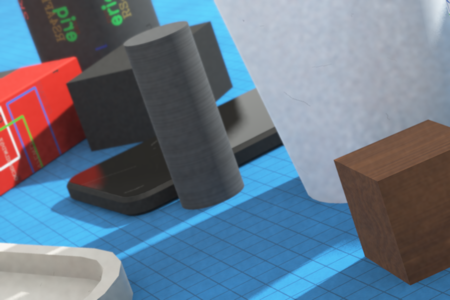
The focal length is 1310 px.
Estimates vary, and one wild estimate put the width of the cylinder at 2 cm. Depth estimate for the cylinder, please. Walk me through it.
Actual span: about 2.5 cm
Edges: (153, 127), (216, 105)
Span in pixels = sqrt((216 - 153)^2 + (127 - 105)^2) = 67 px
Depth = focal length * actual span / span in pixels = 1310 * 2.5 / 67 = 48.9 cm
